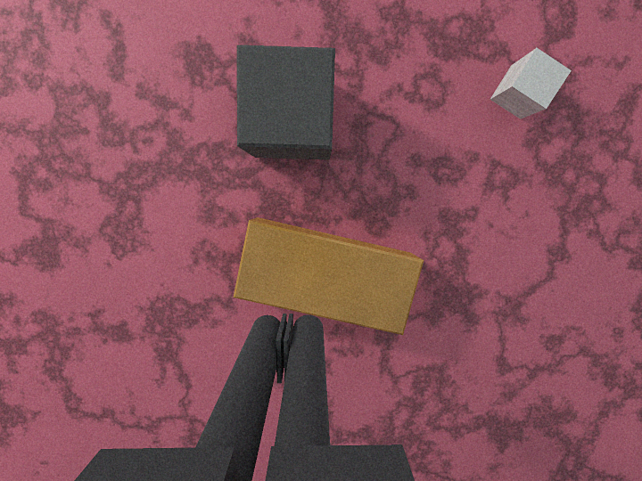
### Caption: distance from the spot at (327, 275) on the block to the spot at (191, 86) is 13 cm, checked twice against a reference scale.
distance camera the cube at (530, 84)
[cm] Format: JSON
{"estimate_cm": 15.9}

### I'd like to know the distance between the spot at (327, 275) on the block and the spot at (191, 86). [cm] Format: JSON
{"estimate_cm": 13}

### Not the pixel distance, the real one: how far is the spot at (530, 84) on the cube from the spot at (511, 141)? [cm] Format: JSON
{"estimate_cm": 3.2}

